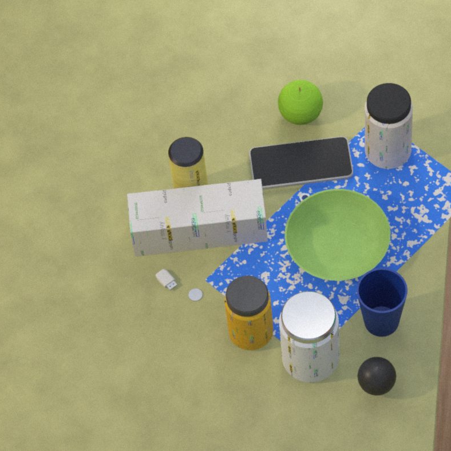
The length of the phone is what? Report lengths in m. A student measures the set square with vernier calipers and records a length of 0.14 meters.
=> Approximately 0.16 meters.
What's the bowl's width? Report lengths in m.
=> Looks like 0.16 meters.
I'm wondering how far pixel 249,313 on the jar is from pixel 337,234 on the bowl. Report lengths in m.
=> Somewhere around 0.26 meters.
